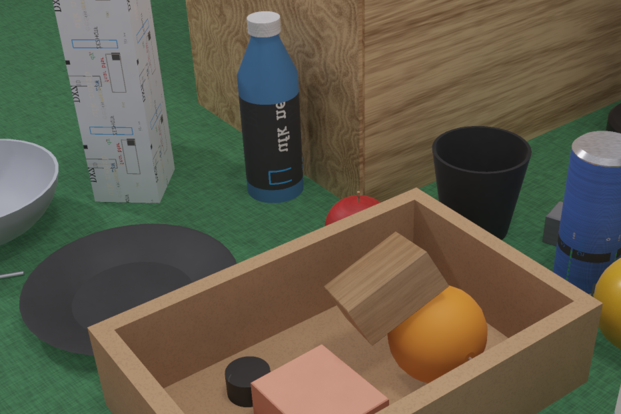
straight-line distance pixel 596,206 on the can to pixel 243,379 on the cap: 30 cm
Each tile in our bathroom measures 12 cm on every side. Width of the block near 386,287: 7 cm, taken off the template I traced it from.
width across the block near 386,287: 7 cm
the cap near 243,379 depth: 64 cm
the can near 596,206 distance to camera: 68 cm
